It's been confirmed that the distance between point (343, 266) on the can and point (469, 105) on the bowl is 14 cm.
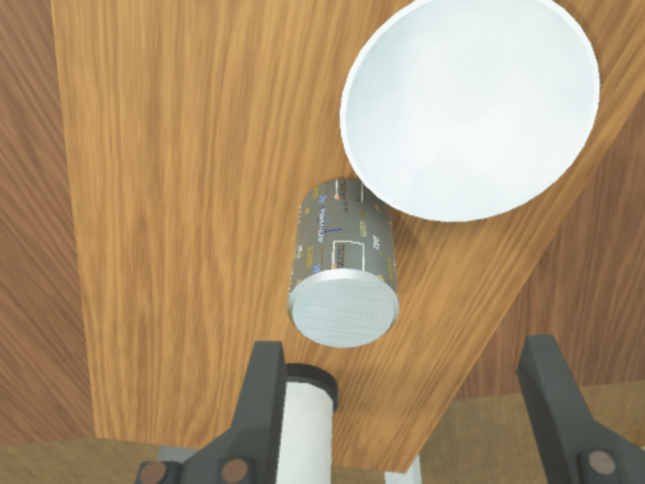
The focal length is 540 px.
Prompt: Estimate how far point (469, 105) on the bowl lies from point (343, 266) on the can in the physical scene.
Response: 14 cm.

